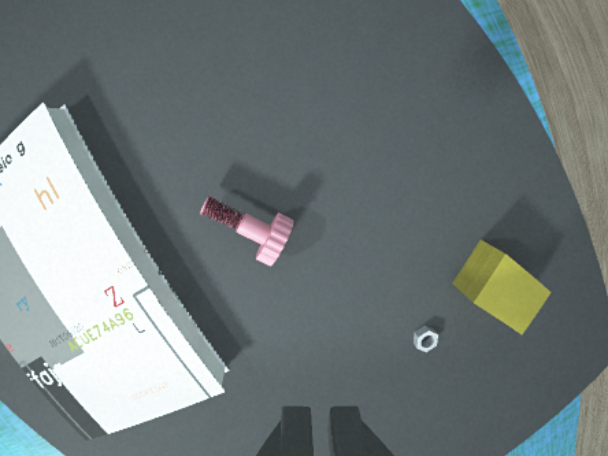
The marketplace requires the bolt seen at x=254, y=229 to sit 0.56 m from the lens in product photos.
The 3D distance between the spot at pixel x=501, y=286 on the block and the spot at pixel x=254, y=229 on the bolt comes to 0.128 m.
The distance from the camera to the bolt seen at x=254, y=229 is 0.158 m.
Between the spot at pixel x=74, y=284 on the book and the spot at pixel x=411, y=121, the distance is 0.188 m.
